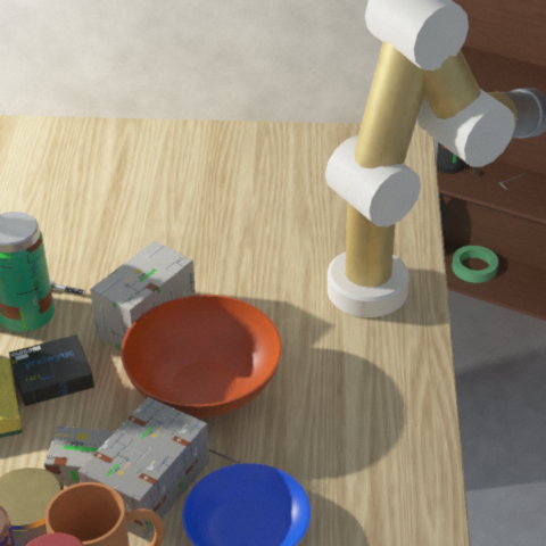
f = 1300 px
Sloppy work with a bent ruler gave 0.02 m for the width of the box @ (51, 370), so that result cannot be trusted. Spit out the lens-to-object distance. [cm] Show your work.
Actual size ≈ 8.4 cm
Opposite edges: (16, 379), (87, 359)
Apparent size = √((87 − 16)² + (379 − 359)²) = 74 px
Distance = focal length × actual size ÷ apparent size = 1300 × 8.4 ÷ 74 = 147.6 cm
